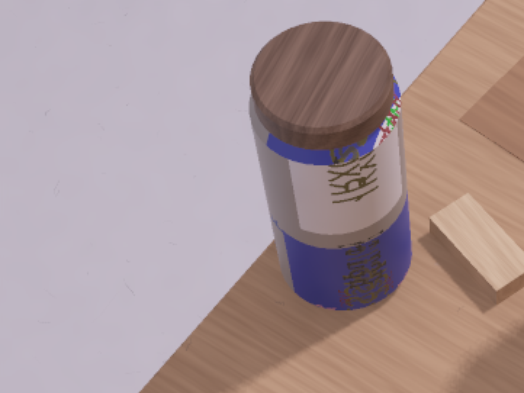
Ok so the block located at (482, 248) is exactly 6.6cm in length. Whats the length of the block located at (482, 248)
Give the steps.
True size ~ 6.6 cm, as given
Answer: 6.6 cm
